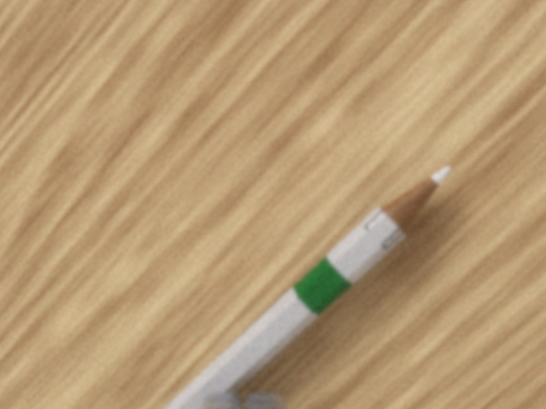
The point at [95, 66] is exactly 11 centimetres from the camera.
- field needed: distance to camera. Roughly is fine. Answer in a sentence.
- No need to estimate: it's 11 centimetres.
